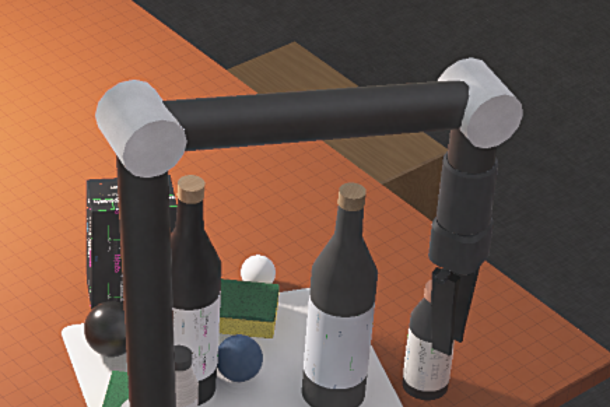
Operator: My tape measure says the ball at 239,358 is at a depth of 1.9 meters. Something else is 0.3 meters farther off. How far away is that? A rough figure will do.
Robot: 2.2 meters
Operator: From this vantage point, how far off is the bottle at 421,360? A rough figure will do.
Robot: 1.9 meters
